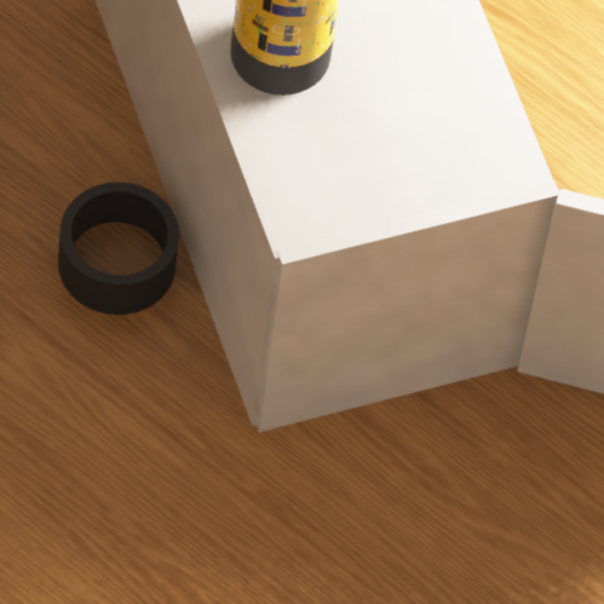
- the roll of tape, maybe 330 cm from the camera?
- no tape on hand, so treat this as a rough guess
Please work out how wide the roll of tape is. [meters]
around 0.09 m
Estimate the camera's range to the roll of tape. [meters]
around 4.17 m
